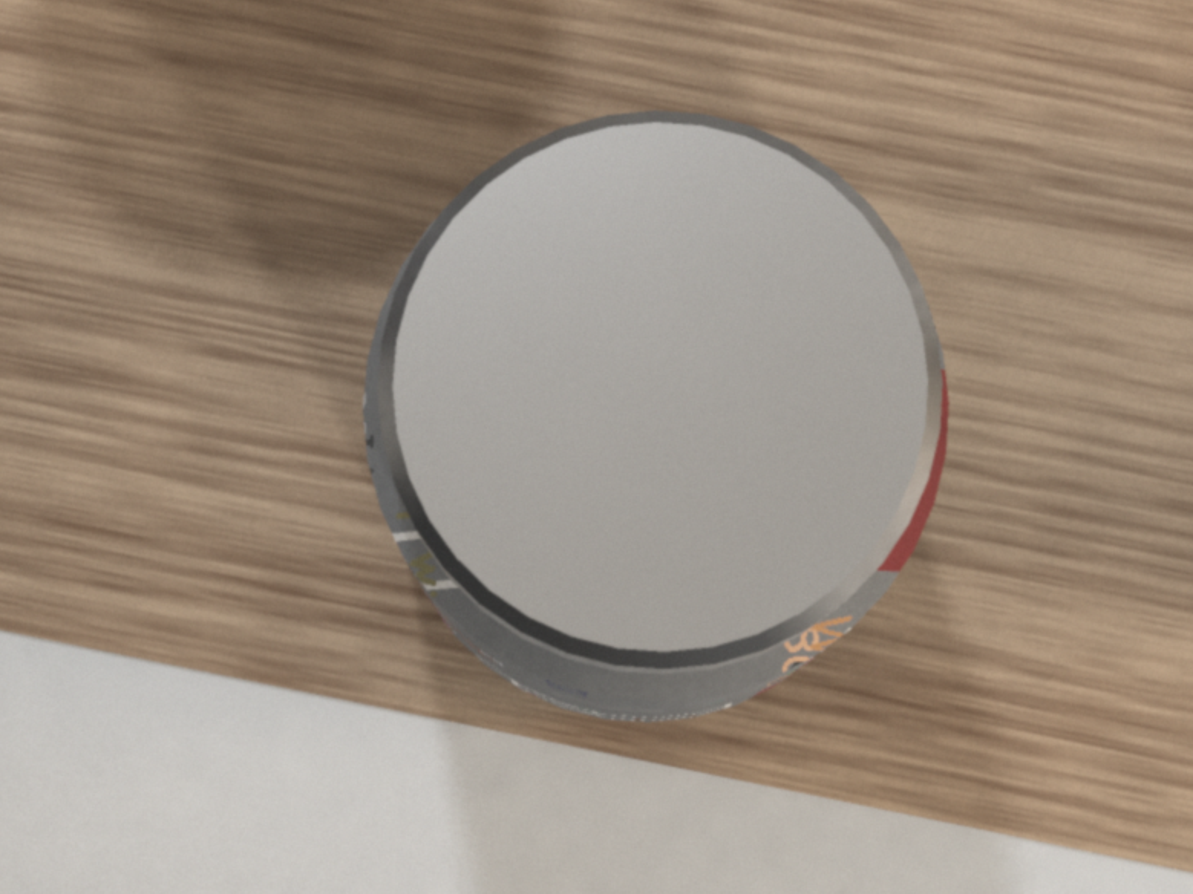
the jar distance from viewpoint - 14.5 inches.
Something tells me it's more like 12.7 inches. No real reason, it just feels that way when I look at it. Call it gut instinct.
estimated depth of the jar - 14.5 inches.
